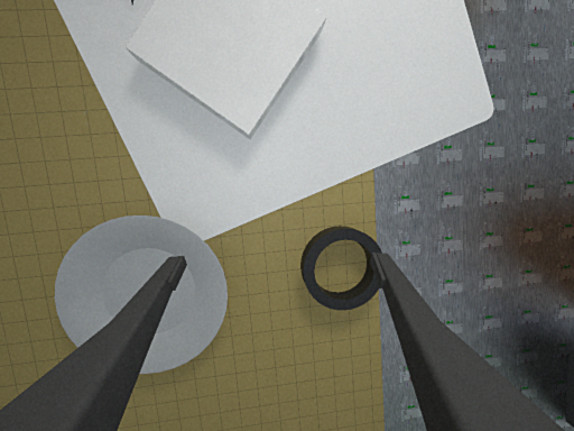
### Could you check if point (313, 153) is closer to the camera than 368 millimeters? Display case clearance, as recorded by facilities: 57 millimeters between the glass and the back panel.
Yes.

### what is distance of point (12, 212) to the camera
About 290 millimeters.

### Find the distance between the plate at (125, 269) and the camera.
About 304 millimeters.

